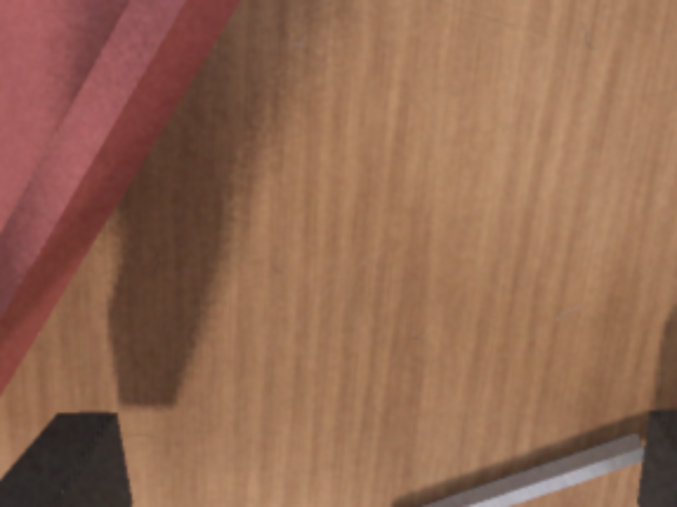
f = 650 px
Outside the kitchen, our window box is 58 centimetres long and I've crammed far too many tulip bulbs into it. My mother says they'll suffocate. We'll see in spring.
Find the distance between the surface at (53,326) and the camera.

about 12 centimetres

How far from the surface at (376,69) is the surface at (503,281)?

about 4 centimetres

